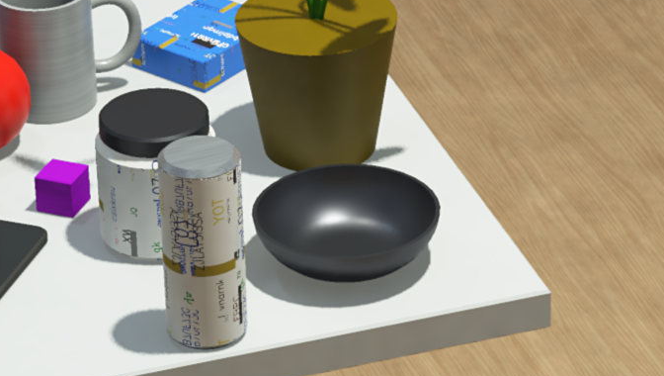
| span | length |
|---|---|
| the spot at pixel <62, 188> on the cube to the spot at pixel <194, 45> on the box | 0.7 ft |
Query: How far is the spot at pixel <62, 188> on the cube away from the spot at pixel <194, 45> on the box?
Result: 0.7 ft
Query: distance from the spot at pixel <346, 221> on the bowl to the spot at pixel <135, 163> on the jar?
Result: roughly 0.5 ft
